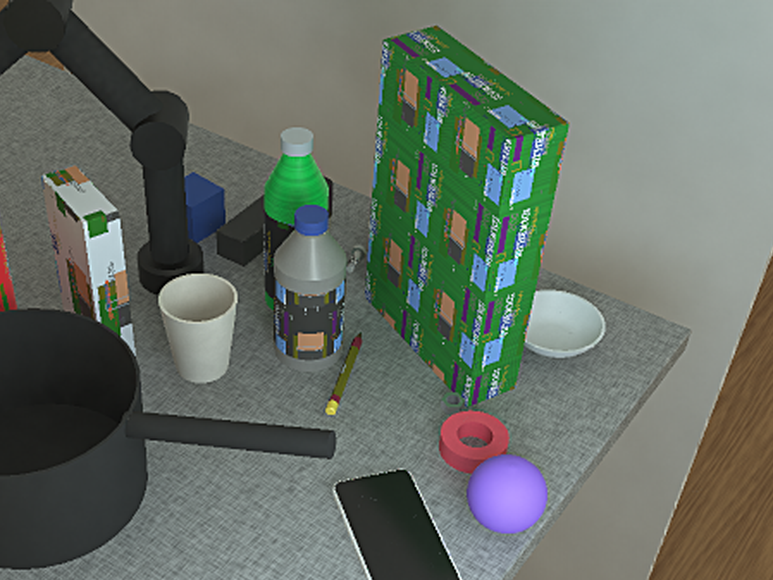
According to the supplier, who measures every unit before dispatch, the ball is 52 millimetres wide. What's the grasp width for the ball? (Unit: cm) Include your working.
Actual size = 5.2 cm (as stated)
There's nothing to calculate: the width is 5.2 cm.
